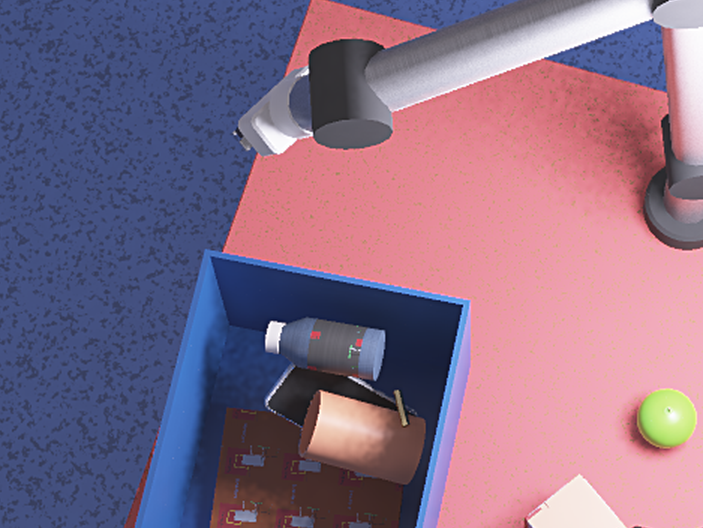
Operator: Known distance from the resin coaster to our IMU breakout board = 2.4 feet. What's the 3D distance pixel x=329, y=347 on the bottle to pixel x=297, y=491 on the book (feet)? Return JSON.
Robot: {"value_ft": 0.7}
